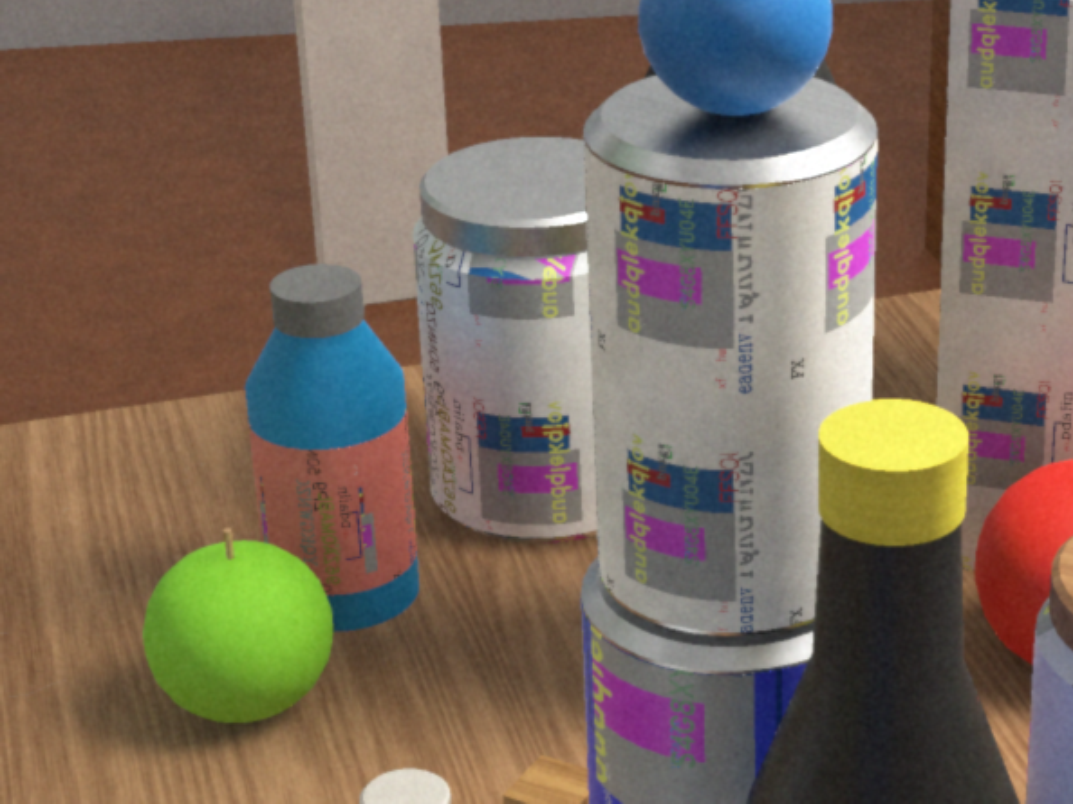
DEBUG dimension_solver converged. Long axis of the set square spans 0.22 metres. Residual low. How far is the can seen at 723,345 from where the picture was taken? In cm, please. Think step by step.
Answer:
True span ≈ 12.3 cm
Edges: (724, 640), (730, 116)
Span in pixels = √((730 - 724)² + (640 - 116)²) = 524 px
Focal length ≈ 2490 px
Depth = focal length · true span / span in pixels = 2490 · 12.3 / 524 = 58.4 cm
